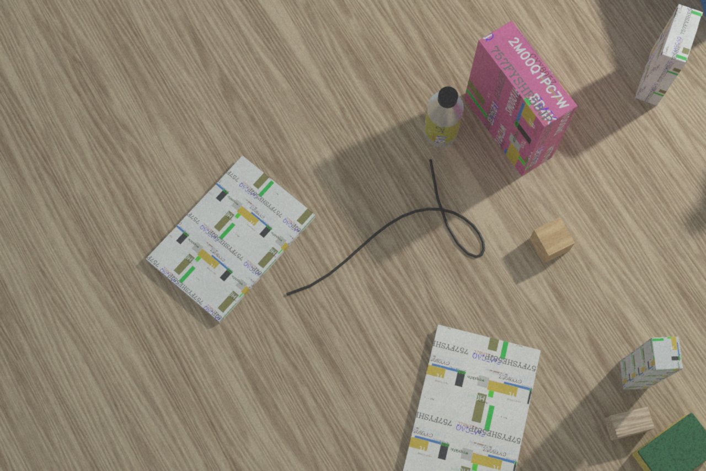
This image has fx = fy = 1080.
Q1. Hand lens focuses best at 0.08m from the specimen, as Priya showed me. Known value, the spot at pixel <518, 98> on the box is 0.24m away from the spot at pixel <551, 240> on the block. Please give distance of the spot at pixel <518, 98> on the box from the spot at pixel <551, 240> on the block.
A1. 0.24m

